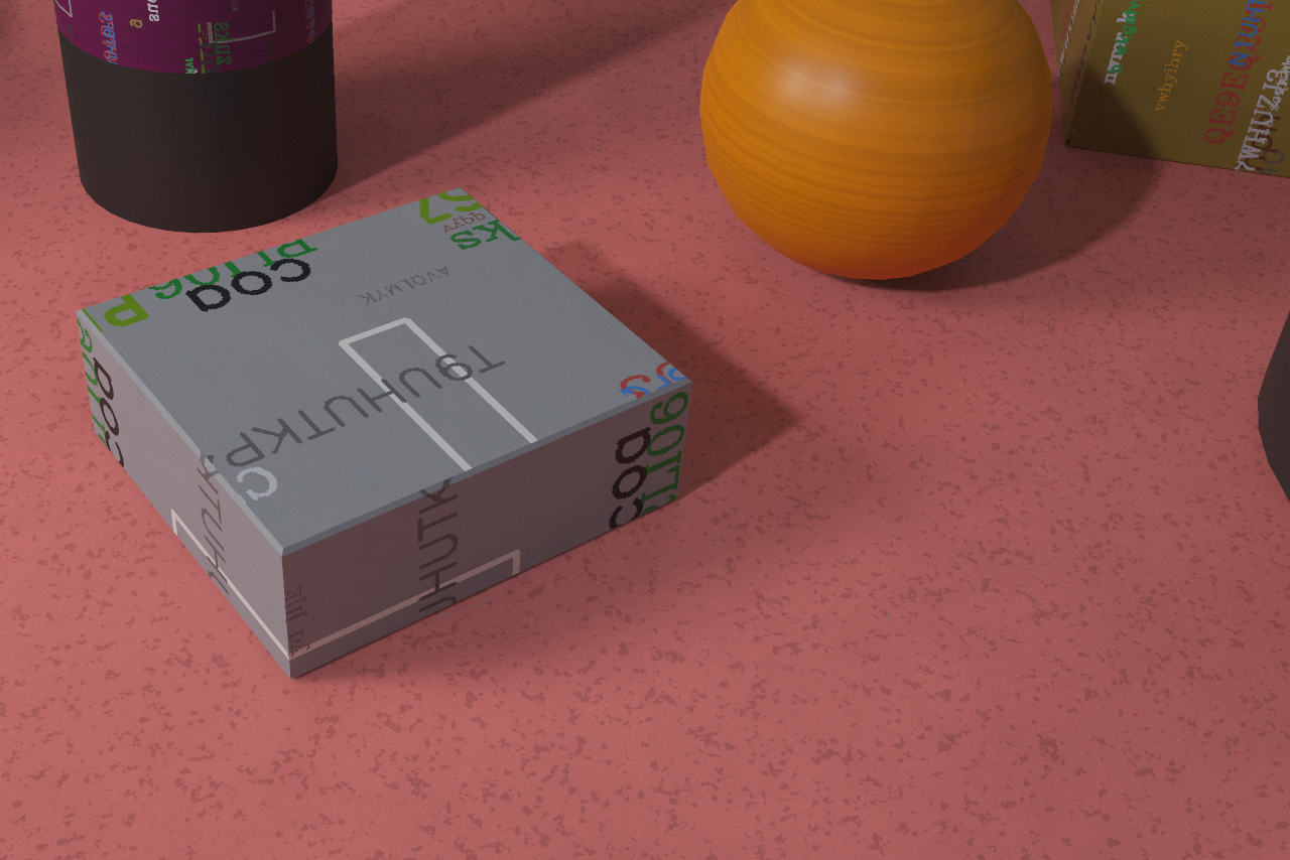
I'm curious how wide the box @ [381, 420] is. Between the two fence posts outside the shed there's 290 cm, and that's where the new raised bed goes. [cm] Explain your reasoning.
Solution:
Depth ~ 32.1 cm
Edges: (156, 508), (596, 302)
Size in pixels = sqrt((596 - 156)**2 + (508 - 302)**2) = 486 px
Focal length ~ 1730 px
True size = depth * size in pixels / focal length = 32.1 * 486 / 1730 = 9.0 cm
